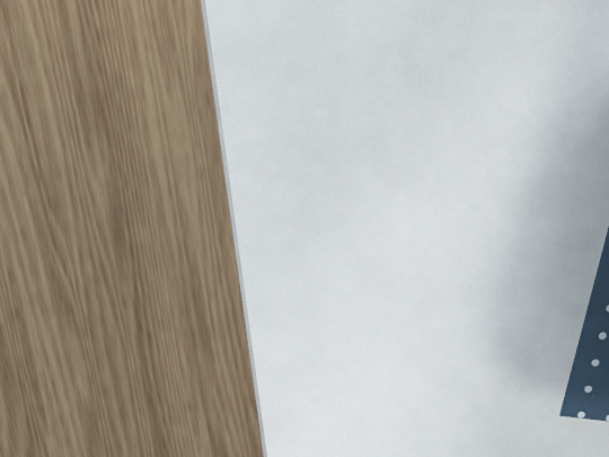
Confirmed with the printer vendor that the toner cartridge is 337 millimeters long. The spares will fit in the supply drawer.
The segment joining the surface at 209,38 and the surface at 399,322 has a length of 152 millimeters.
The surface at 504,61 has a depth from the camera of 339 millimeters.
